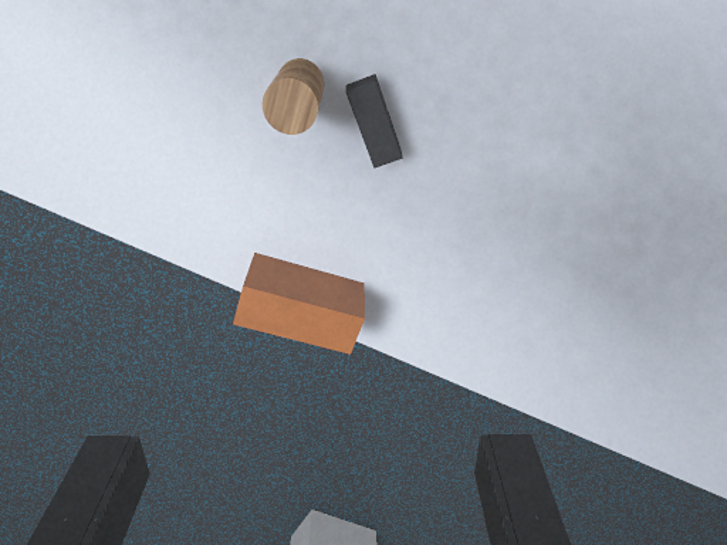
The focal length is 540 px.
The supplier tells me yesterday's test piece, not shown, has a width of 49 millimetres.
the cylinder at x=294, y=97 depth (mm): 316
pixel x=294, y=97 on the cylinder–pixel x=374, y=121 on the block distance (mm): 71
